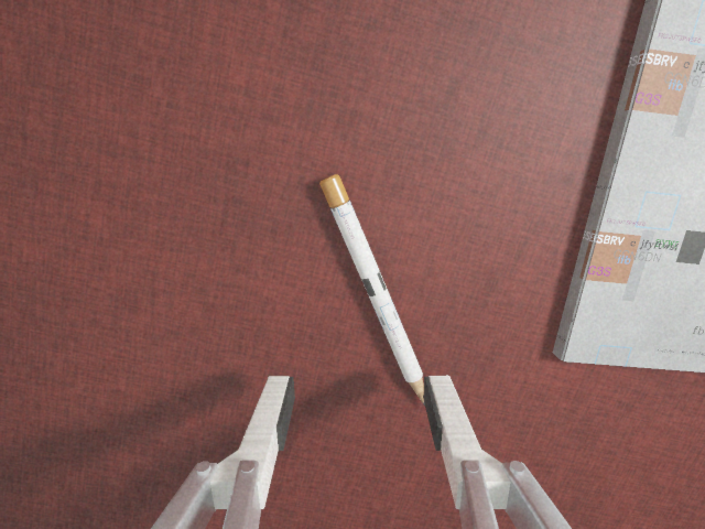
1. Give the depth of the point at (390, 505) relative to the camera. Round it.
Approximately 24 cm
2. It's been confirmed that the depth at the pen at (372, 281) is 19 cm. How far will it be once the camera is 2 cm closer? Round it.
17 cm
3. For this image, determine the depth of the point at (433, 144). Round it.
Approximately 18 cm
